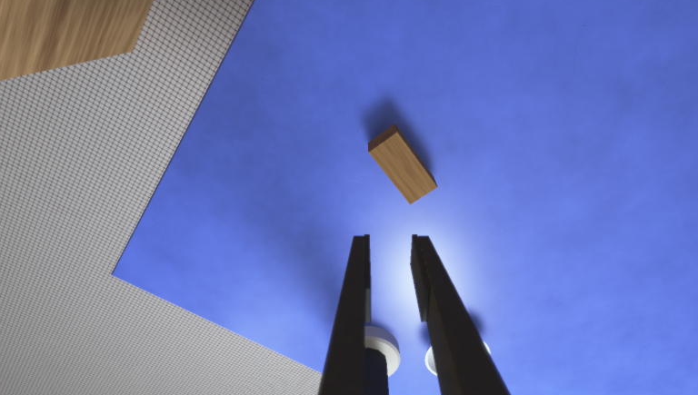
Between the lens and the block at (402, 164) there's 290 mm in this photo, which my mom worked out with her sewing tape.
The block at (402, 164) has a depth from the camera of 290 mm.
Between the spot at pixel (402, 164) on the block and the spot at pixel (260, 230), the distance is 146 mm.
